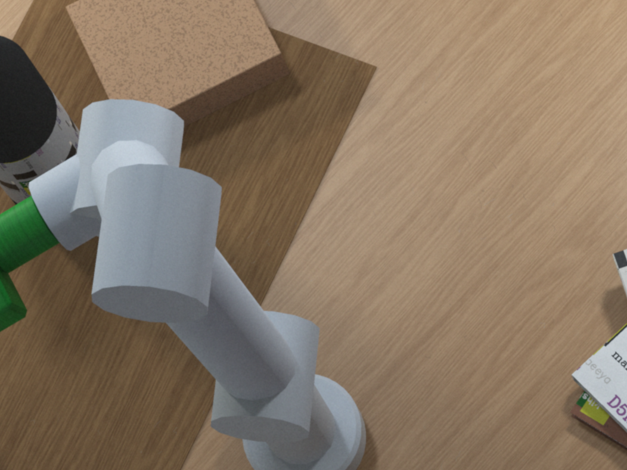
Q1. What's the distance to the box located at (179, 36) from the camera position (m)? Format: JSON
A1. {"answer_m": 2.2}

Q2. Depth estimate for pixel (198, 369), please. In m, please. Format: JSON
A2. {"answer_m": 2.14}

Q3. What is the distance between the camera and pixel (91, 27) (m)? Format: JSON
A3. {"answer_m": 2.22}

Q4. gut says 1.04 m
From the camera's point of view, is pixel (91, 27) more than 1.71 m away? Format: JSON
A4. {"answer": true}

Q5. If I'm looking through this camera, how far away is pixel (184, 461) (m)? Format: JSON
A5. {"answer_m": 2.11}

